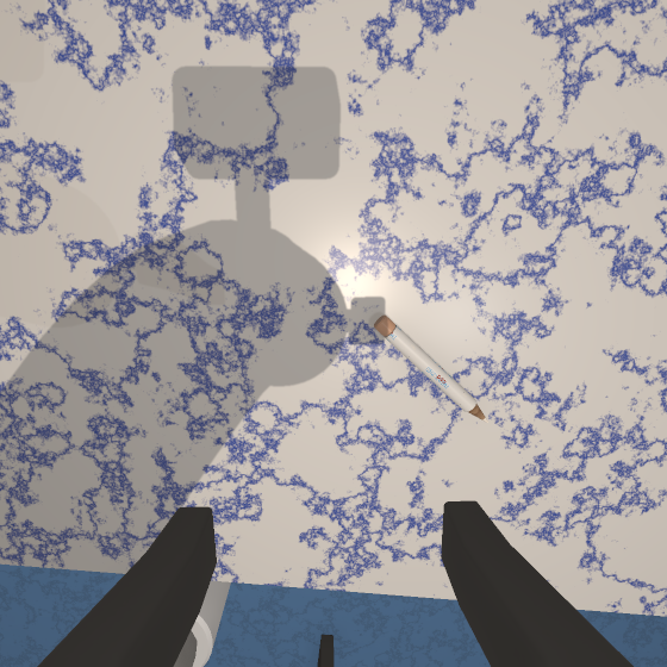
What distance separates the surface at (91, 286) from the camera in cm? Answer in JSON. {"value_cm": 30}
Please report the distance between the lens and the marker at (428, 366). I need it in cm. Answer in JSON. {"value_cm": 30.6}
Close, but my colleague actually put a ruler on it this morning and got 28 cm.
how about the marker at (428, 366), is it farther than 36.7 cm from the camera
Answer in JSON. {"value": false}
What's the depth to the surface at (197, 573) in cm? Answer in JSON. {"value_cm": 8.7}
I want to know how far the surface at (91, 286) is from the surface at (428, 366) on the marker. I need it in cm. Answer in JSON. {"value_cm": 23.7}
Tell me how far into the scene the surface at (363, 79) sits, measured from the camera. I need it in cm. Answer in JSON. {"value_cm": 25}
